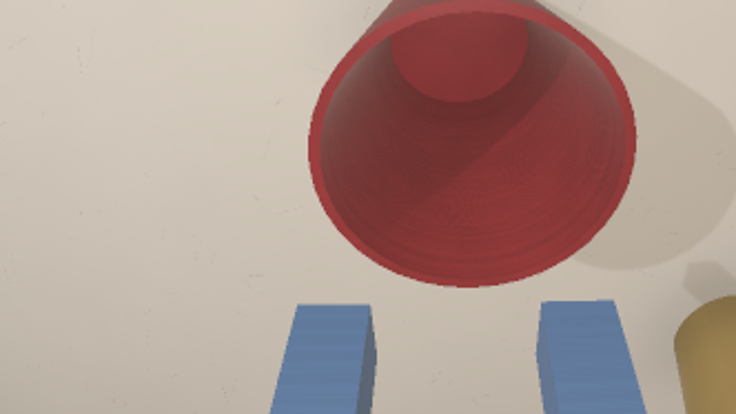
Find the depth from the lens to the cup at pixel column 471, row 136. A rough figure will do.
Around 23 centimetres.
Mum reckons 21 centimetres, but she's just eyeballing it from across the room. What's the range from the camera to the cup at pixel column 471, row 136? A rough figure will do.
Around 23 centimetres.
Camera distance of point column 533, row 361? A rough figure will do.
Around 34 centimetres.
